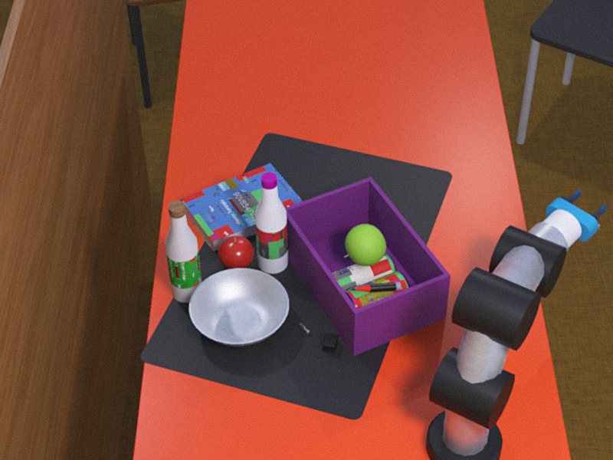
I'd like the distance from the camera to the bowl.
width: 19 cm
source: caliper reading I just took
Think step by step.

Physical size = 19.0 cm (as stated)
Edges: (189, 307), (288, 307)
Size in the image = 288 - 189 = 99 px
Focal length: about 1180 px
Depth = focal length * physical size / size in the image = 1180 * 19.0 / 99 = 226.5 cm
